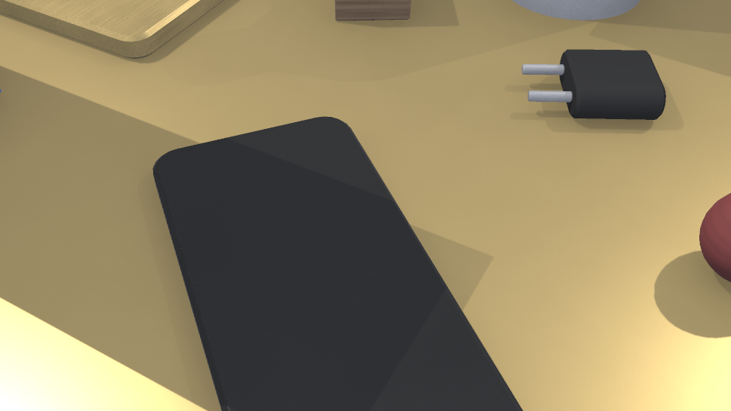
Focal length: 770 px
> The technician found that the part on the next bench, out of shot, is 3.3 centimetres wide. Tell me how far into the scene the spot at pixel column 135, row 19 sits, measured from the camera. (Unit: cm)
~34.4 centimeters
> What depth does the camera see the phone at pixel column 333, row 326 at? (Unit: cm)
~22.6 centimeters
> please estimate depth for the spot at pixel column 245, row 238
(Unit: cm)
~25.2 centimeters
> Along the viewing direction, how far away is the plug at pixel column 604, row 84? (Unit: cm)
~30.7 centimeters
